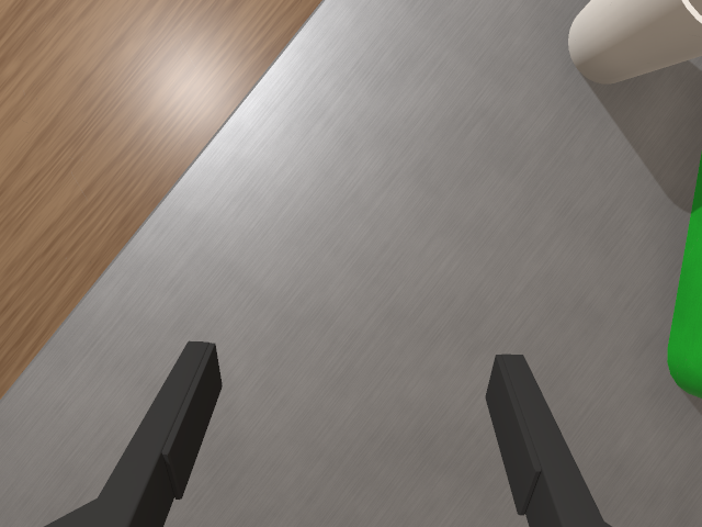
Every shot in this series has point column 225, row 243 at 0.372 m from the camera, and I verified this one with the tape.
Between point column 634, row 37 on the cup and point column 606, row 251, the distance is 0.172 m.
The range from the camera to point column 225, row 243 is 0.372 m.
